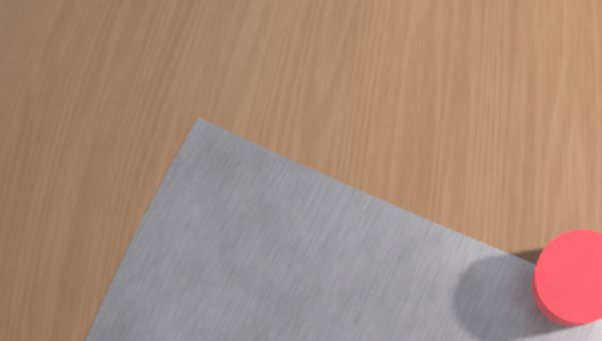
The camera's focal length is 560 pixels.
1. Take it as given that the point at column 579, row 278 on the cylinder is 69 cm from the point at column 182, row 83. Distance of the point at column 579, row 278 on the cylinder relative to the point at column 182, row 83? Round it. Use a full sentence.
Between the point at column 579, row 278 on the cylinder and the point at column 182, row 83, the distance is 69 cm.
